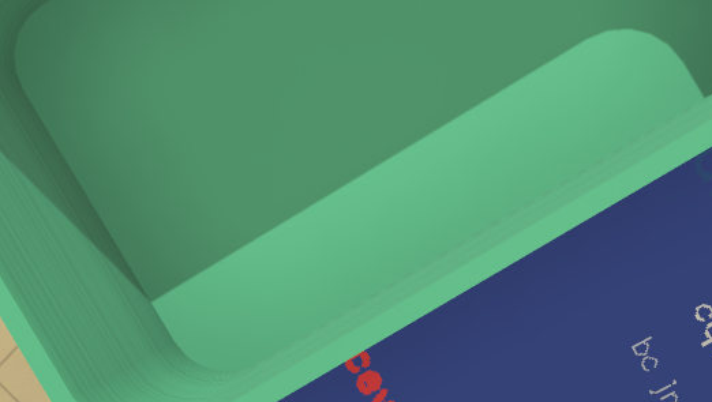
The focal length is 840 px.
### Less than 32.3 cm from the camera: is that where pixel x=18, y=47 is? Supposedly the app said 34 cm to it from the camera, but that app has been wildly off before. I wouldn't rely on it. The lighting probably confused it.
Yes.

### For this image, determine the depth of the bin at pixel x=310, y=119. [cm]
I'd estimate 25.8 cm.

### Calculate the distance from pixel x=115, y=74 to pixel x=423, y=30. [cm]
approx 9.5 cm

